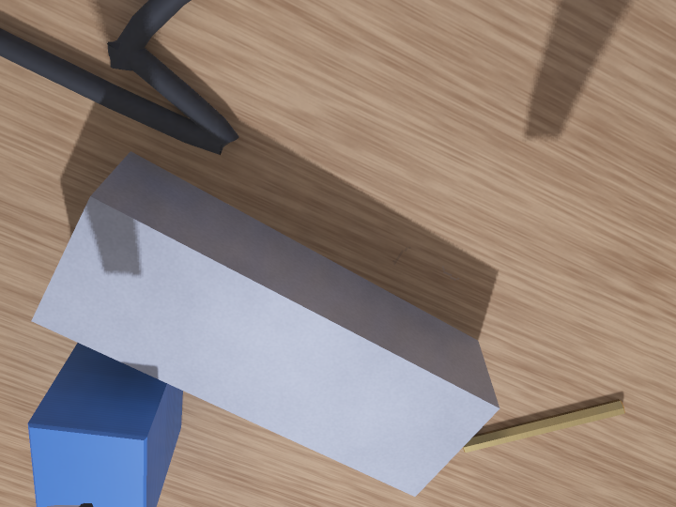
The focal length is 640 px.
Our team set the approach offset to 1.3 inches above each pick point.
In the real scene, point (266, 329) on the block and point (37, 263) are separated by 3 inches, point to point.
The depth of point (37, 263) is 7 inches.
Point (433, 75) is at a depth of 6 inches.
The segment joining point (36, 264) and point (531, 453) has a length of 6 inches.
